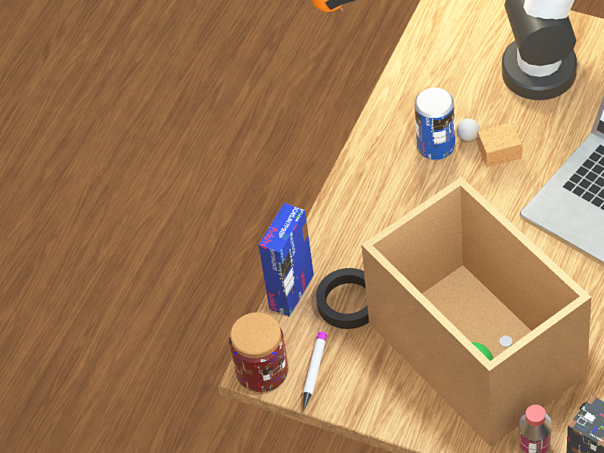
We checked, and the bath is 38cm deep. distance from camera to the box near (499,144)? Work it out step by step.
True size ≈ 7.0 cm
Edges: (479, 149), (520, 139)
Size in pixels = √((520 - 479)² + (149 - 139)²) = 42 px
Focal length ≈ 2040 px
Distance from the camera = focal length × true size / size in pixels = 2040 × 7.0 / 42 = 340.0 cm
